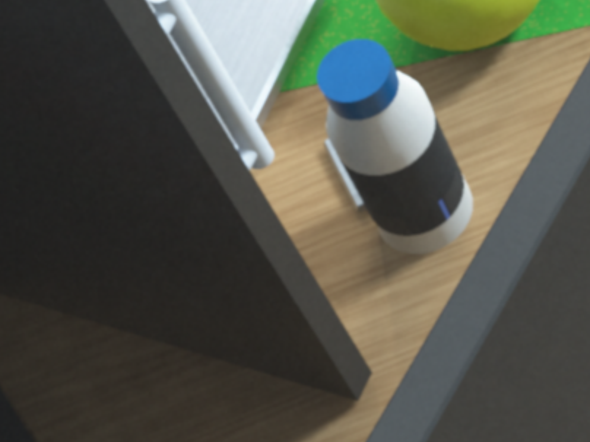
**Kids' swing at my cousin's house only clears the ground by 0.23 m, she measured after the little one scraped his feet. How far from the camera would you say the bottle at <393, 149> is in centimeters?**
90.2 centimeters.

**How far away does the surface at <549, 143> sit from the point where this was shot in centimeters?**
Close to 56.9 centimeters.

